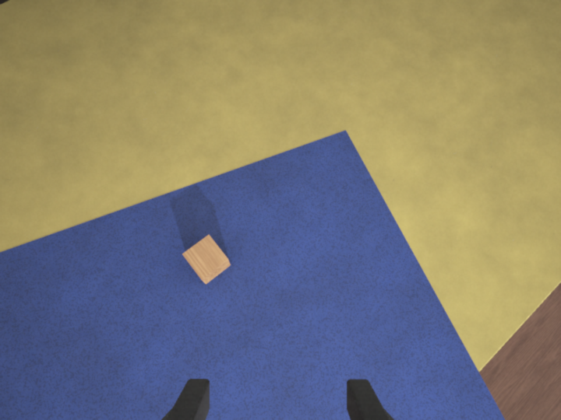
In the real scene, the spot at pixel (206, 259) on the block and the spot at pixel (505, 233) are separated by 0.352 m, point to point.
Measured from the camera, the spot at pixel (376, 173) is 0.454 m away.
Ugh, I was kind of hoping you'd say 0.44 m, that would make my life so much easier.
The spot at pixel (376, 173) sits 0.454 m from the camera.
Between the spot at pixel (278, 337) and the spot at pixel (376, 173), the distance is 0.229 m.
